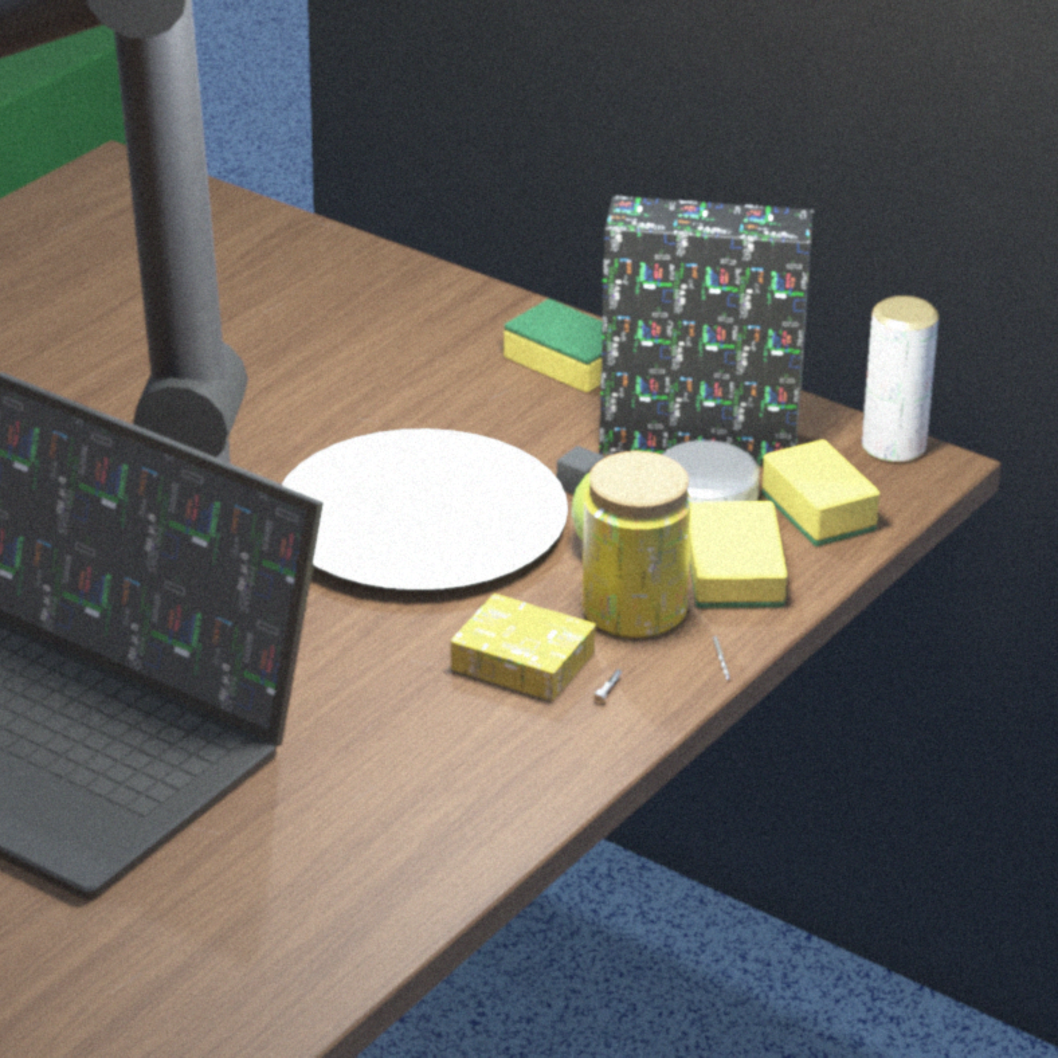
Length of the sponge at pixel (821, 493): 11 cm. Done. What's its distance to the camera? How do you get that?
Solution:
Physical span ≈ 11.0 cm (given)
Edge pixels: (779, 451), (861, 533)
Span in the image = √((861 − 779)² + (533 − 451)²) = 116 px
Focal length ≈ 3190 px
Distance = focal length × physical span ÷ span in the image = 3190 × 11.0 ÷ 116 = 302.5 cm
